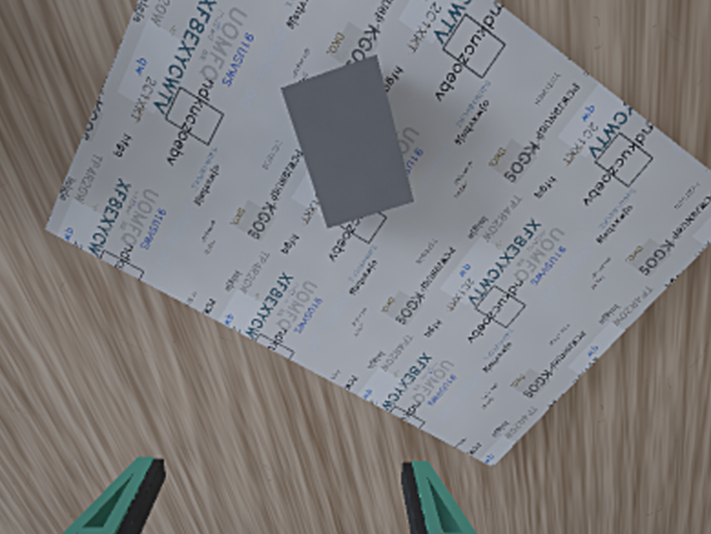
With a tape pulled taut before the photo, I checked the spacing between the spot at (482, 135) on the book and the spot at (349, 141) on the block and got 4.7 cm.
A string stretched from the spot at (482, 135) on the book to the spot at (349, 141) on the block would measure 4.7 cm.
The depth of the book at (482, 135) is 13.6 cm.
